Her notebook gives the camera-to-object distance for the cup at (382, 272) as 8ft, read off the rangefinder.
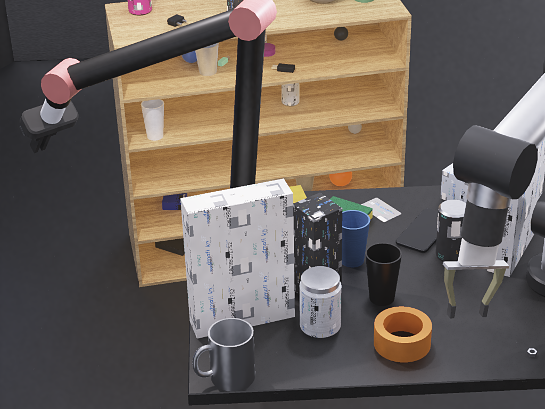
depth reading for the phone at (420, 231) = 9ft
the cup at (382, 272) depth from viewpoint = 8ft
